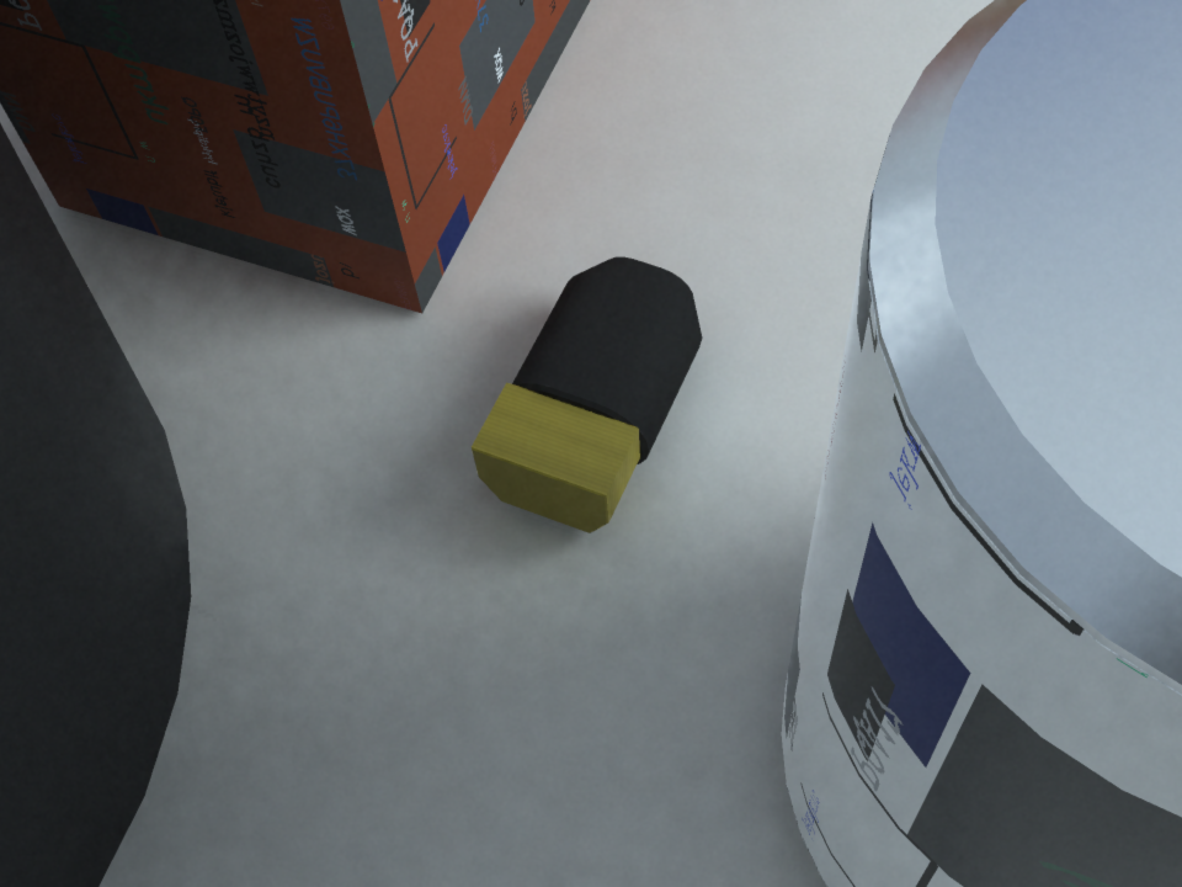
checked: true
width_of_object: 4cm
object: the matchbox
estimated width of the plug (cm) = 2
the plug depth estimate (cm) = 20
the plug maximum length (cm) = 4
